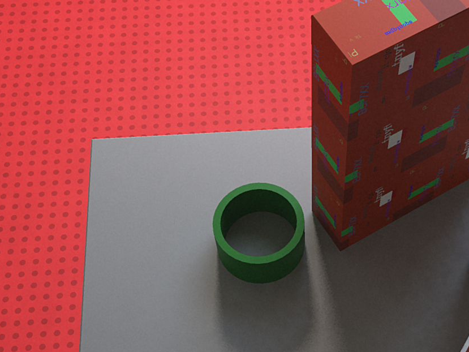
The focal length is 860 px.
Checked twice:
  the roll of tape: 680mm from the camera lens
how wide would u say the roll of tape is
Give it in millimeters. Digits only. 68
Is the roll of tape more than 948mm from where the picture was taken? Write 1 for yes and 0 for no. 0
